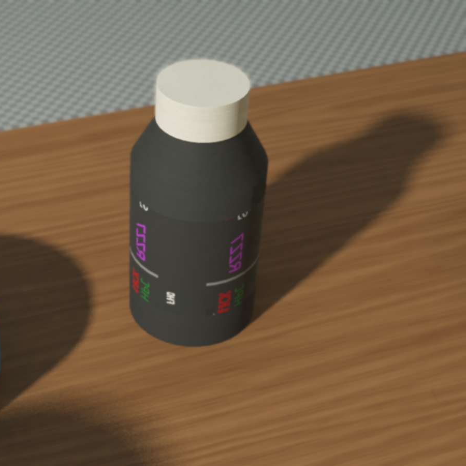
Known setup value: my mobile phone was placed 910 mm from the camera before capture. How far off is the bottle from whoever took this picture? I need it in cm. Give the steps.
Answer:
Actual size: about 4.5 cm
Edges: (129, 201), (264, 204)
Size in pixels = sqrt((264 - 129)^2 + (204 - 201)^2) = 135 px
Focal length: about 1090 px
Distance from the camera = focal length * actual size / size in pixels = 1090 * 4.5 / 135 = 36.3 cm
